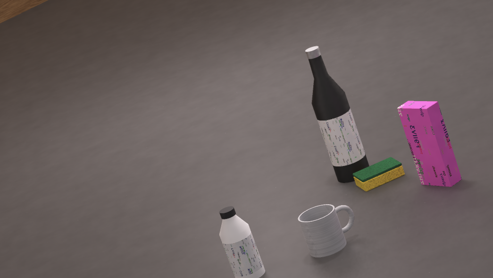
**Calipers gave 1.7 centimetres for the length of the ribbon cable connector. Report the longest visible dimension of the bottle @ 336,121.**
About 29 centimetres, I think.

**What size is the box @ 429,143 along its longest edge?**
close to 18 centimetres

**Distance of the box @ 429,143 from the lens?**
That's 321 centimetres.

